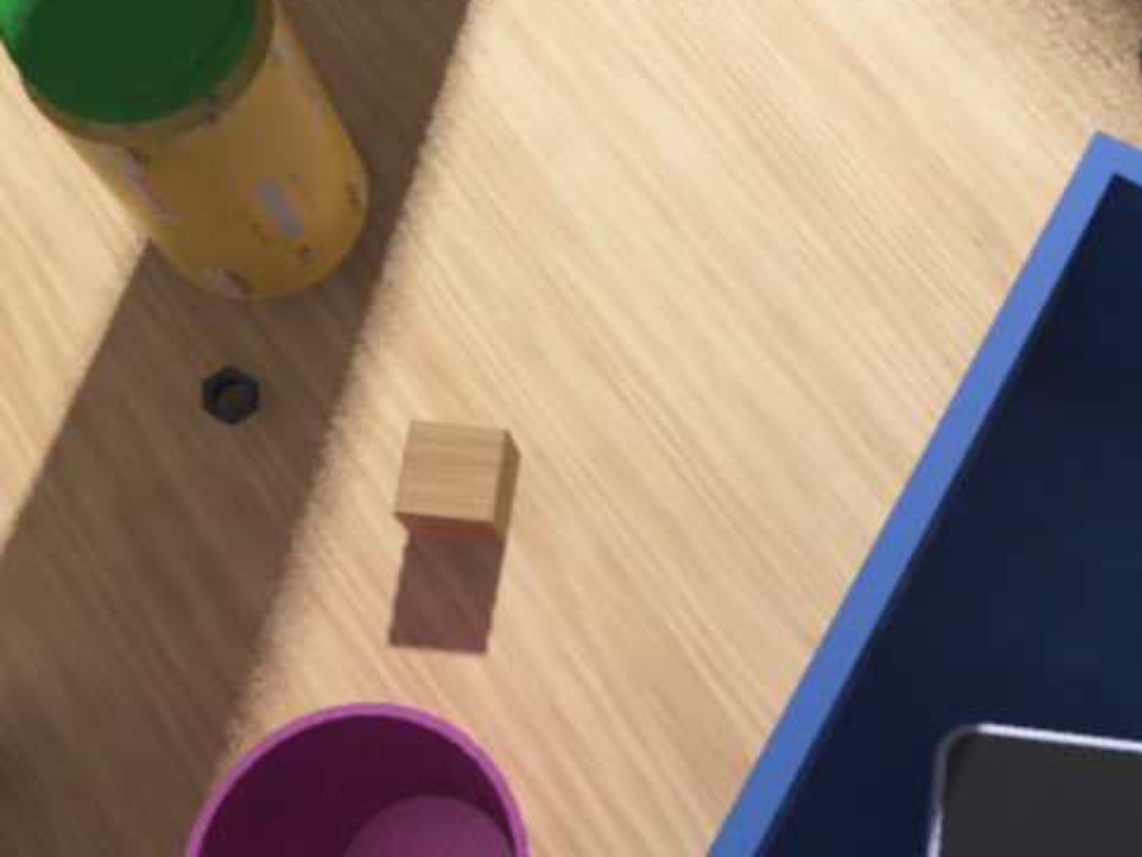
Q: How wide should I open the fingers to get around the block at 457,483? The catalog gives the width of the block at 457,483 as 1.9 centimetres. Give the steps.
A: True size = 1.9 cm (given)
There's nothing to calculate: the width is 1.9 cm.
